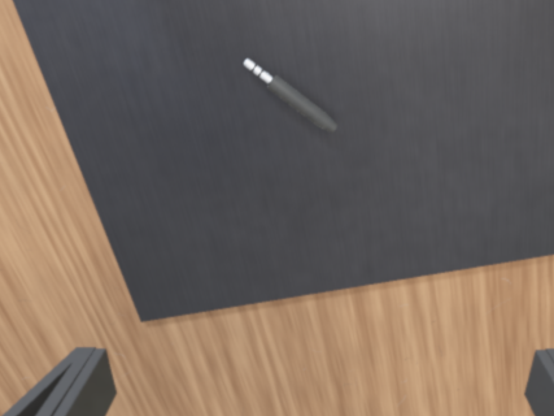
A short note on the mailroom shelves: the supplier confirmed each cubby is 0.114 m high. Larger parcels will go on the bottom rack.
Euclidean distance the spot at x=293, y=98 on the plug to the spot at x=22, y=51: 0.119 m
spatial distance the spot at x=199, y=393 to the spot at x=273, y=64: 0.202 m
